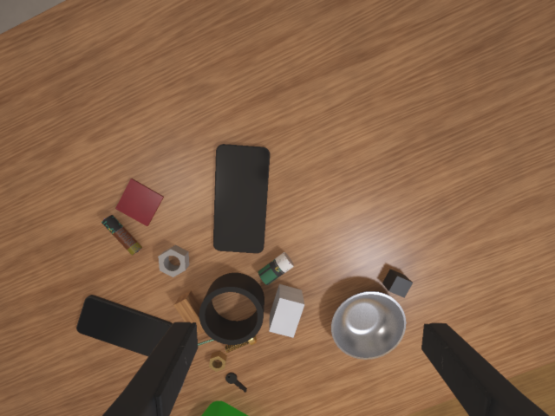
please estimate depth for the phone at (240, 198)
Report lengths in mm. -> 416 mm
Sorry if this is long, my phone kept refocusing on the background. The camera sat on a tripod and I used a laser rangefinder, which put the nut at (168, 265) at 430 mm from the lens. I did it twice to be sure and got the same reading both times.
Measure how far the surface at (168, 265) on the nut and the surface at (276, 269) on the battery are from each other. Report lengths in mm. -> 163 mm
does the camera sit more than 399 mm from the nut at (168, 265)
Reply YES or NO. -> YES
